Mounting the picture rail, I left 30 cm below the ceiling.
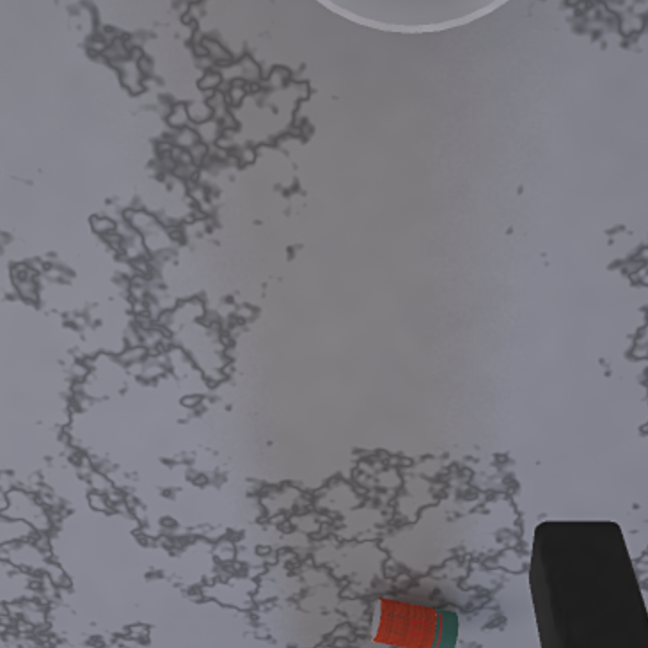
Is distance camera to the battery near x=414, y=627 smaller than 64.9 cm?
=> yep
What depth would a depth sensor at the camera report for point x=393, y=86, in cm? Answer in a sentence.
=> Relative to the camera, point x=393, y=86 sits at a depth of 40.8 cm.
